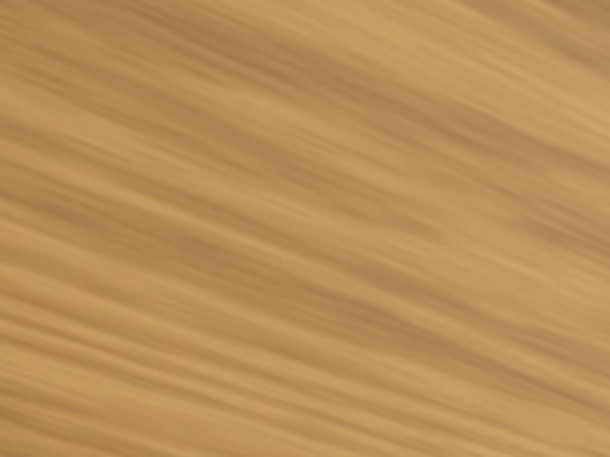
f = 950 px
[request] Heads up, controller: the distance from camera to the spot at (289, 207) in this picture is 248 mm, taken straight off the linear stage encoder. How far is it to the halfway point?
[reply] That would be 124 mm.
